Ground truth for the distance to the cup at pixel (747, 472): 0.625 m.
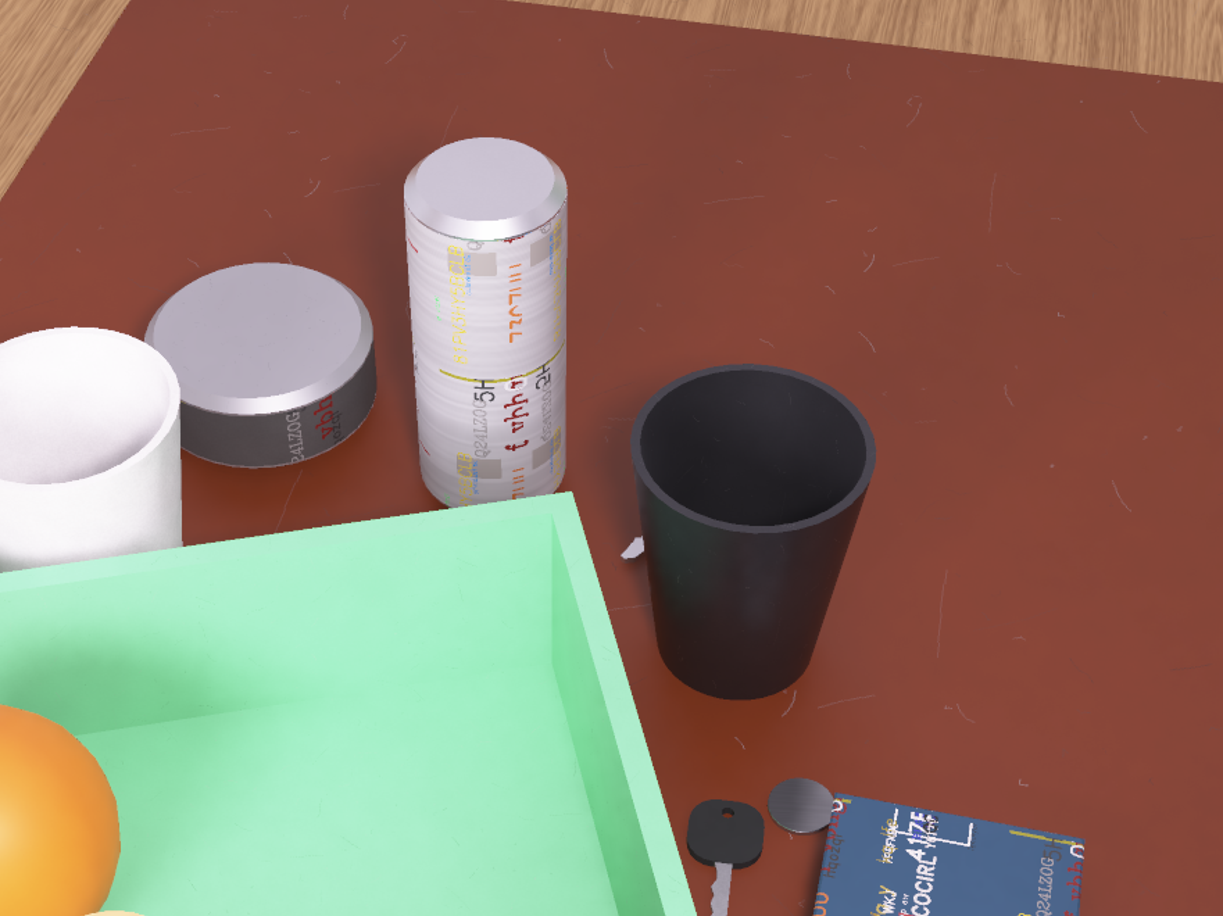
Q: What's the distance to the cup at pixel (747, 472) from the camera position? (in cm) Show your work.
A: Distance ~ 62.5 cm (as stated)
So the depth is 62.5 cm.
